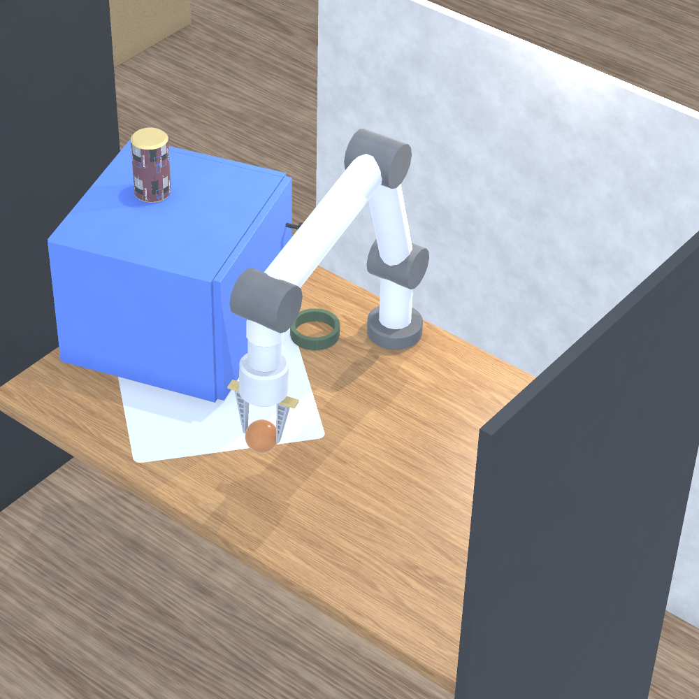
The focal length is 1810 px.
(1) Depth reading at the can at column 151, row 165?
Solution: 3.18 metres, roughly.
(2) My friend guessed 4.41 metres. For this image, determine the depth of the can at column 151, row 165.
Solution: The camera is 3.18 metres from the can at column 151, row 165.
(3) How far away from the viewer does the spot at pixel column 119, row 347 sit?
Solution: It's about 3.25 metres away.
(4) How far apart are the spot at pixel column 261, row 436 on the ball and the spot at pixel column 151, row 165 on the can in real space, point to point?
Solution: About 0.54 metres.
